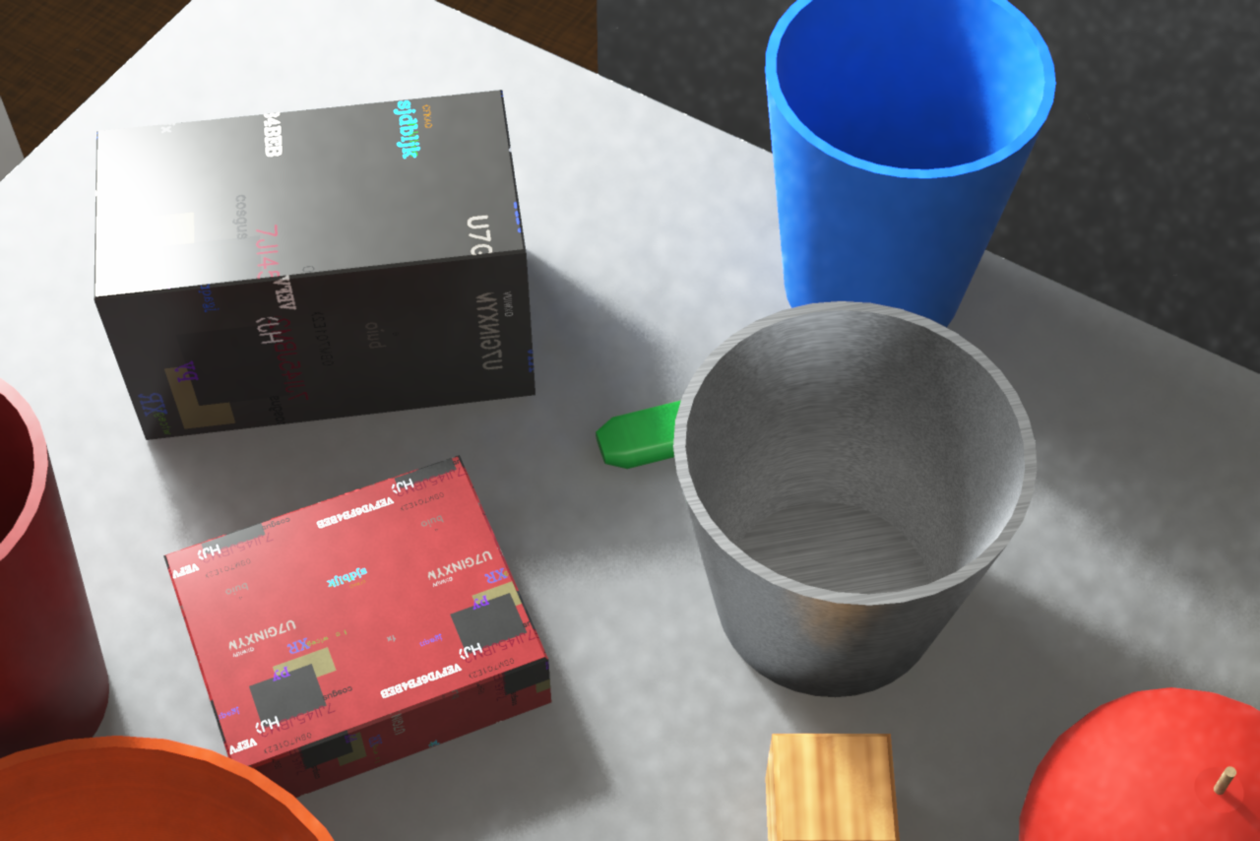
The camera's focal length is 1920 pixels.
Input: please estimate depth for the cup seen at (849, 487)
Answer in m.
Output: 0.559 m.
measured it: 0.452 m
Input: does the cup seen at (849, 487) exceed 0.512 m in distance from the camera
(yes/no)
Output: No.
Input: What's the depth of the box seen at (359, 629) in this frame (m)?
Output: 0.416 m.
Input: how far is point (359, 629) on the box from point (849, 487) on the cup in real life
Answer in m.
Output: 0.12 m.
